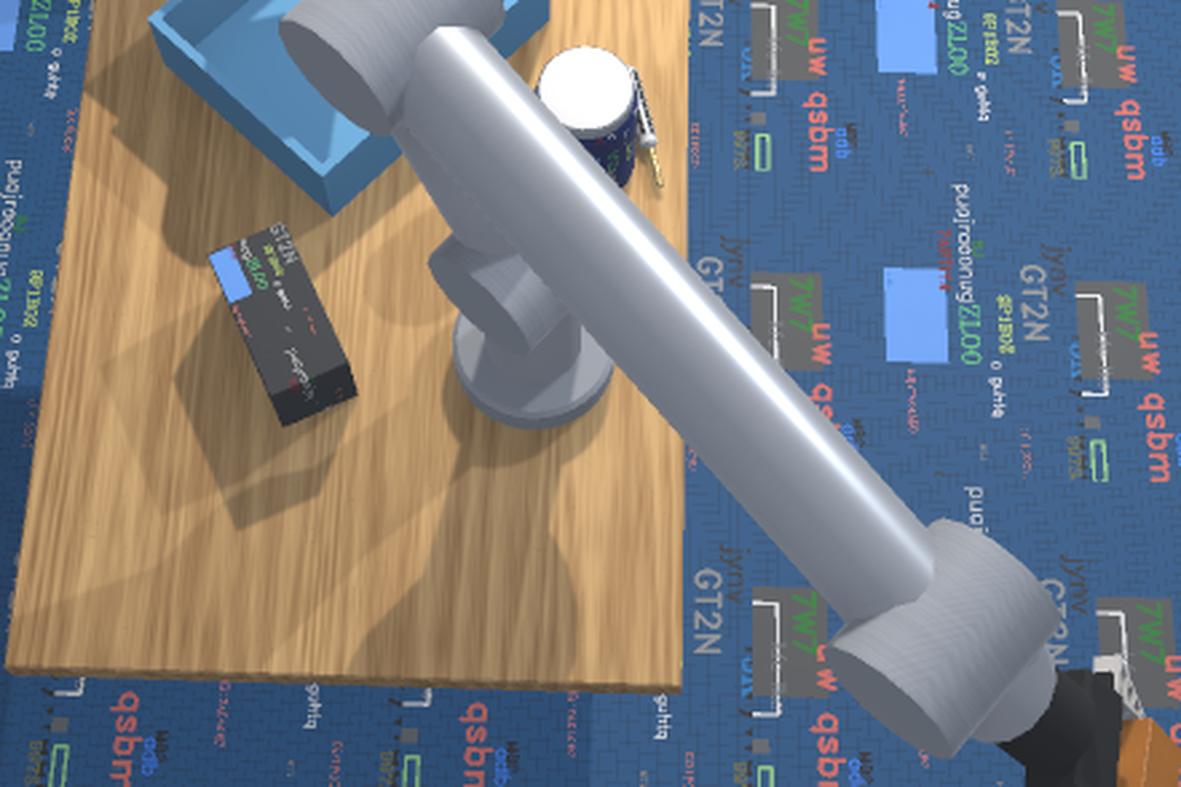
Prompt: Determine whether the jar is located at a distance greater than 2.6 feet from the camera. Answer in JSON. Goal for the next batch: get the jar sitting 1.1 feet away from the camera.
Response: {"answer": true}

